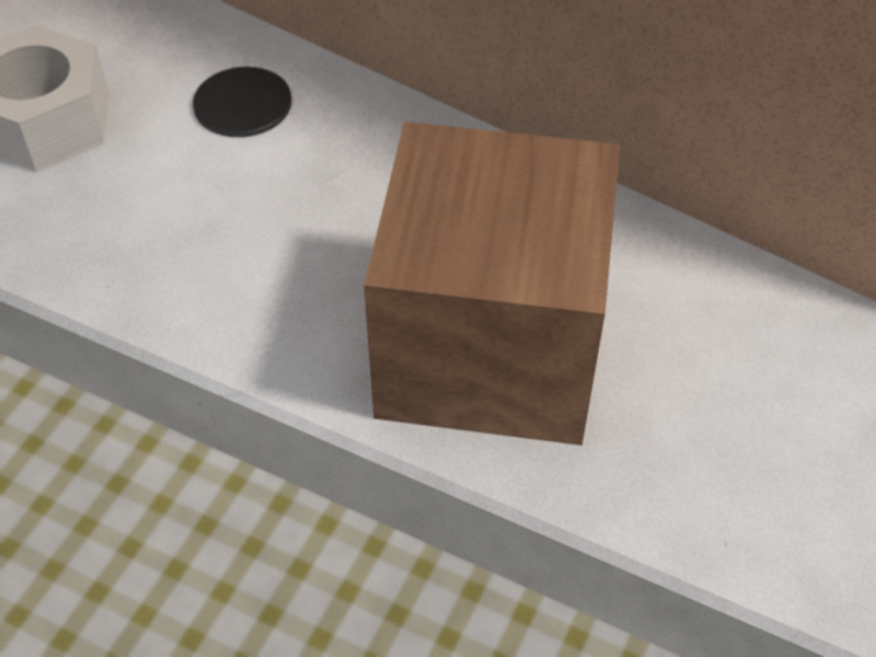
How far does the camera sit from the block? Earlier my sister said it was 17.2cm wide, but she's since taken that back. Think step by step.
Real size ≈ 4.4 cm
Endpoints: (368, 270), (606, 295)
Apparent size = √((606 − 368)² + (295 − 270)²) = 239 px
Focal length ≈ 1230 px
Depth = focal length × real size / apparent size = 1230 × 4.4 / 239 = 22.6 cm
